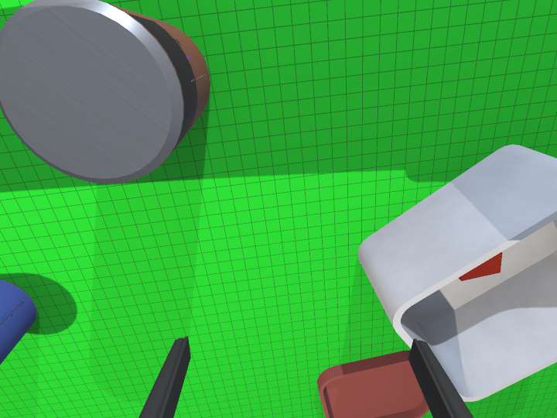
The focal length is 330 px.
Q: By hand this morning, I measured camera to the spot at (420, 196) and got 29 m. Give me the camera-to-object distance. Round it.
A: 29 m can't be right. It looks like about 29 cm.
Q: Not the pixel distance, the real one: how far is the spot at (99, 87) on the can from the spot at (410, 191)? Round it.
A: 24 cm.
